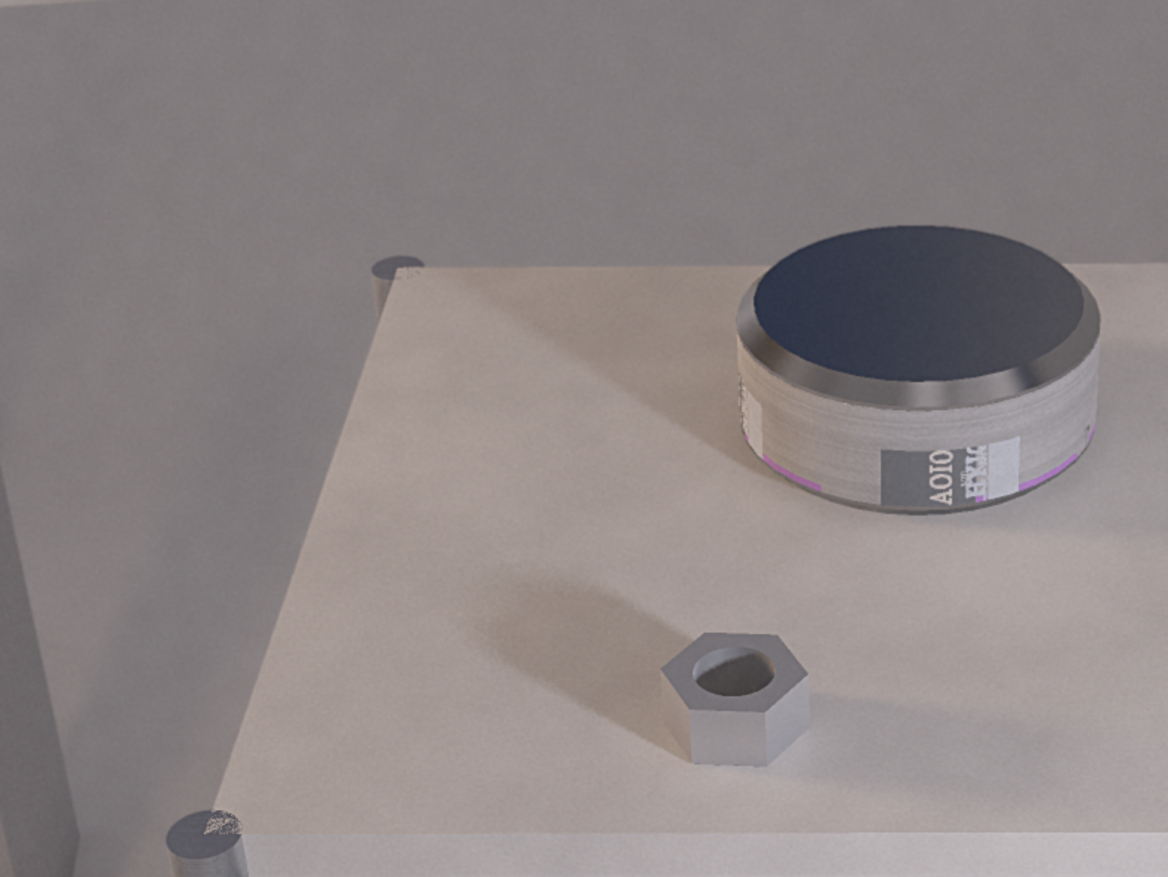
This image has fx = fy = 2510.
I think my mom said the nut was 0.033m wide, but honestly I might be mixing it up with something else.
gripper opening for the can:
0.082m.
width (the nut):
0.029m.
